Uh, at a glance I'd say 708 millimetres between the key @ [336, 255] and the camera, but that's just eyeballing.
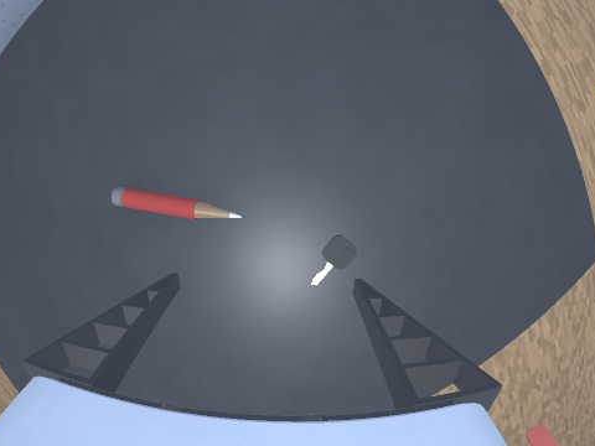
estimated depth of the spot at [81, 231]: 269 millimetres
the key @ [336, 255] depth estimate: 265 millimetres
